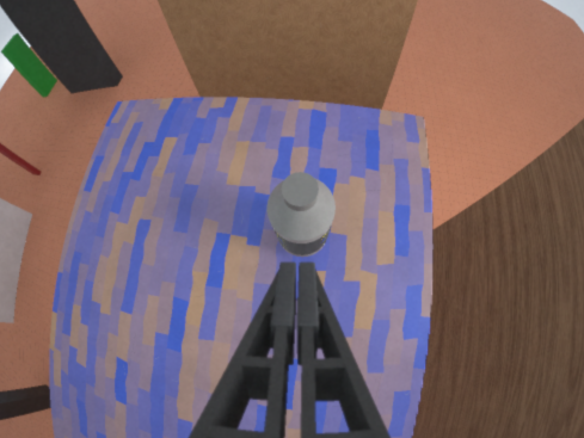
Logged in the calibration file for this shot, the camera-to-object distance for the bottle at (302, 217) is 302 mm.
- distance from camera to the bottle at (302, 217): 302 mm.
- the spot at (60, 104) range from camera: 2058 mm.
